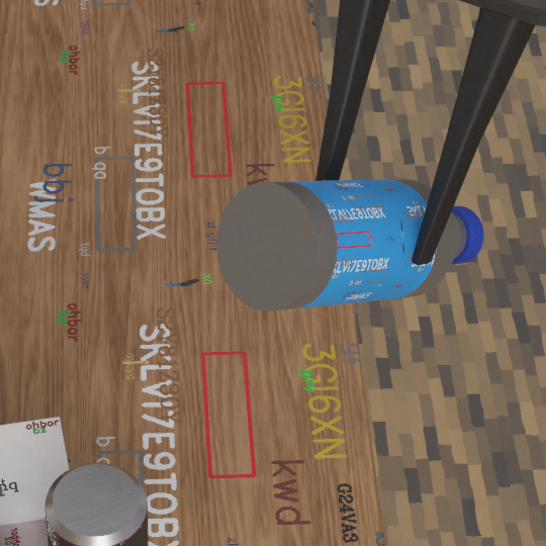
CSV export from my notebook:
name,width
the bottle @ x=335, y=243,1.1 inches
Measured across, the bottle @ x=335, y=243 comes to 1.1 inches.
